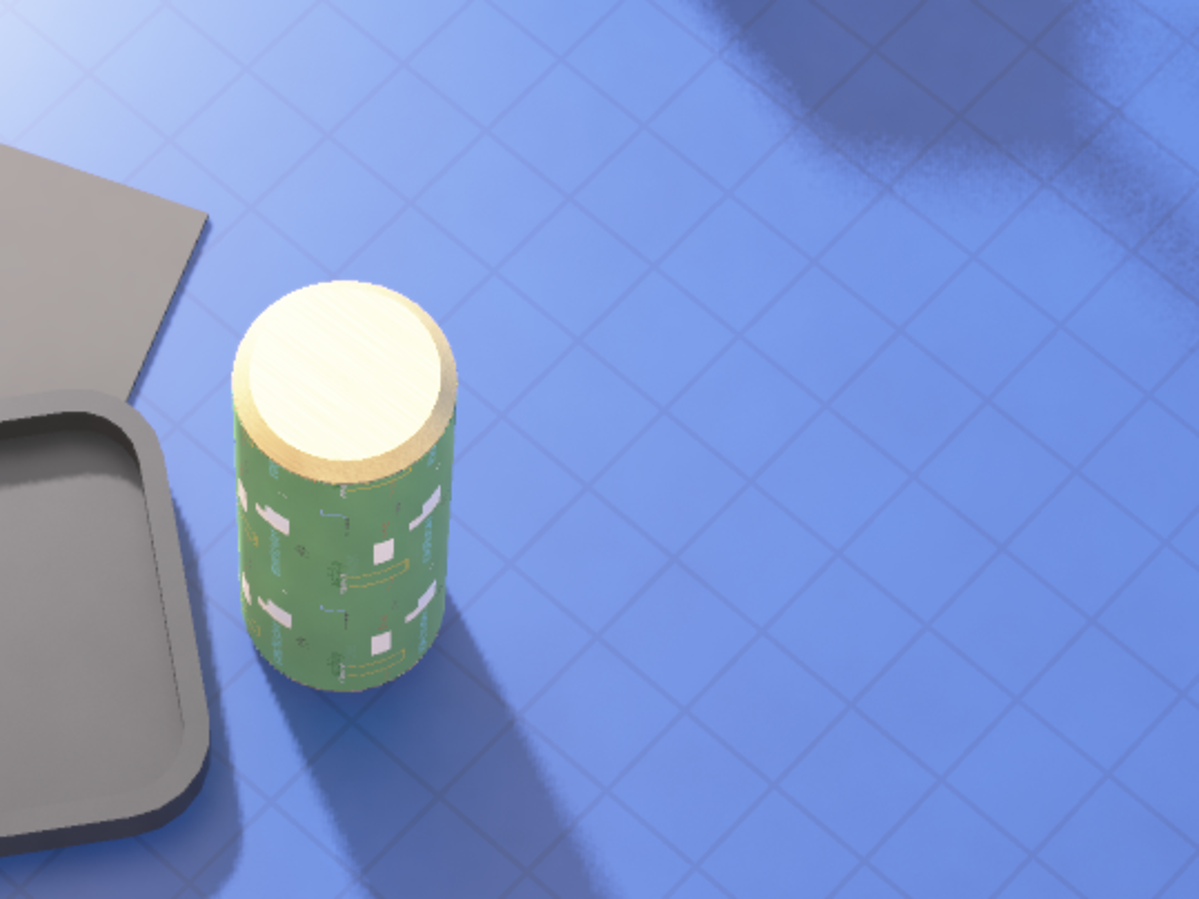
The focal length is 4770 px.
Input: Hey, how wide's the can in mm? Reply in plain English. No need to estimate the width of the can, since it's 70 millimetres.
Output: The can measures 70 millimetres across.
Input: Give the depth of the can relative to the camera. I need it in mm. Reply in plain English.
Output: The can is at a depth of 1523 millimetres.
